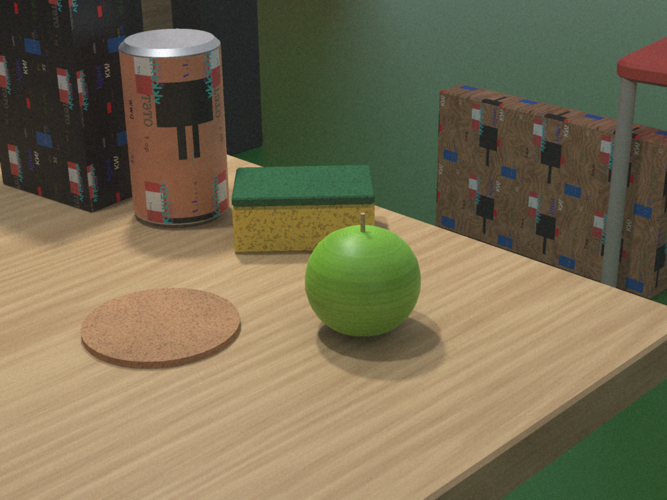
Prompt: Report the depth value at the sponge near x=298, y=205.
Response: 26.9 in

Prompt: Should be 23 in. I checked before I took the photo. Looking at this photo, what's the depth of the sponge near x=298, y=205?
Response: 23 in

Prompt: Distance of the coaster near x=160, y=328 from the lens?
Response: 20.1 in

